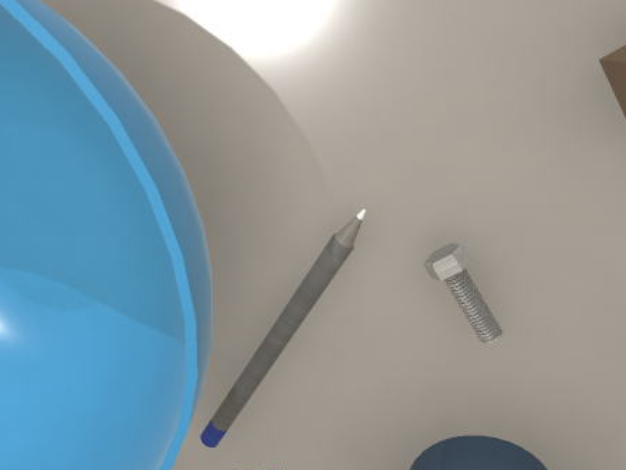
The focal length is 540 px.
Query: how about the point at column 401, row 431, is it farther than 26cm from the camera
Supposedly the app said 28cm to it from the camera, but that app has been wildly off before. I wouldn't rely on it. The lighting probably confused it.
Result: Nope
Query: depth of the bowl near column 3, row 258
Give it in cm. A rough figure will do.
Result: 22cm
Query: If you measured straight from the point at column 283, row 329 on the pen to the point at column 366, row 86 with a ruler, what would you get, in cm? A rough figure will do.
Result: 9cm
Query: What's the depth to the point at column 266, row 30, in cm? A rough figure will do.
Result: 17cm
